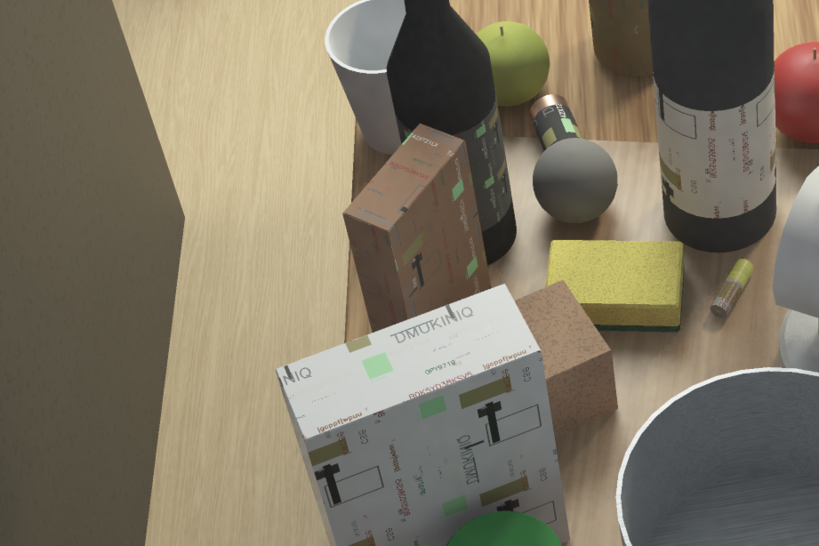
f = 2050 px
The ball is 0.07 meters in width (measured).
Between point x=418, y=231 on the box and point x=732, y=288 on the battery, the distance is 0.28 meters.
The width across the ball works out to 0.07 meters.
